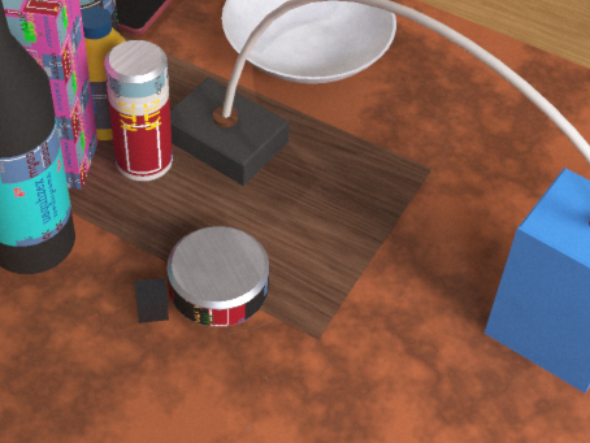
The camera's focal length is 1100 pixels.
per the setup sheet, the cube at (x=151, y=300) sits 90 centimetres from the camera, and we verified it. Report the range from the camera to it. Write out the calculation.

Depth: about 90.0 cm (your figure)
So the depth is 90.0 cm.
